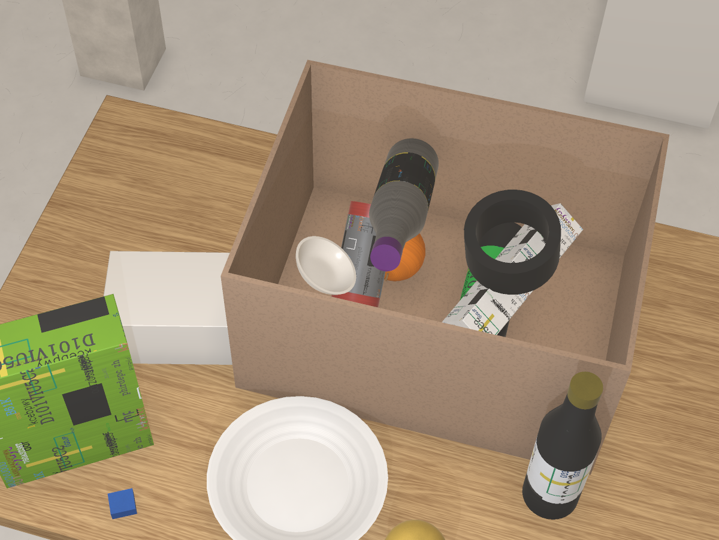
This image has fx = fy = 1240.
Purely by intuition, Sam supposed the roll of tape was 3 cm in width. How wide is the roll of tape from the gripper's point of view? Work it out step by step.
Distance ≈ 129.2 cm
Endpoints: (464, 242), (560, 242)
Span in the image = 560 − 464 = 96 px
Real span = distance × span in the image / focal length = 129.2 × 96 / 1240 = 10.0 cm
